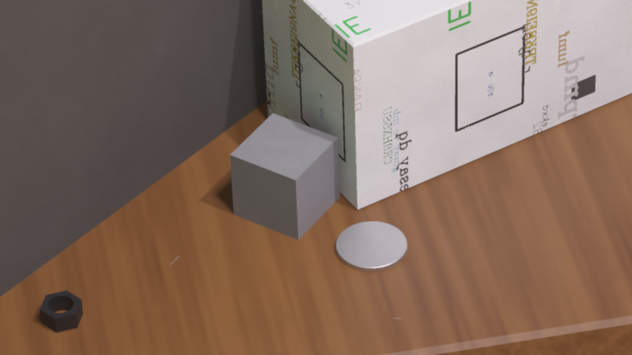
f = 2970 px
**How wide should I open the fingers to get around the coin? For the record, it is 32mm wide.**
32mm wide.

